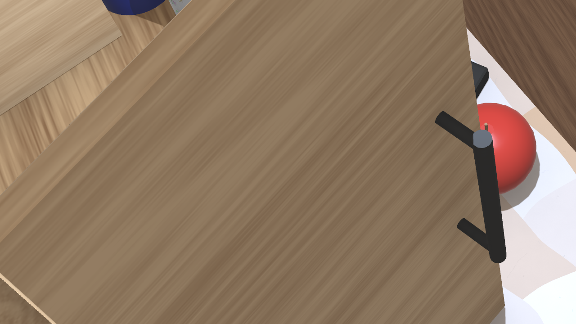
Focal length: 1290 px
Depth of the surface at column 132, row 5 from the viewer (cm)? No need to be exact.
about 123 centimetres

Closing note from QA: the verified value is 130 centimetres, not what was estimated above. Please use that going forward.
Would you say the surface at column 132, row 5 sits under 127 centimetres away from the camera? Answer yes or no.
no

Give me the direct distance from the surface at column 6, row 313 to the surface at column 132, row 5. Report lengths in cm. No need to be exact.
about 79 centimetres

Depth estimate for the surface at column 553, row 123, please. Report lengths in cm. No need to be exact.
about 217 centimetres

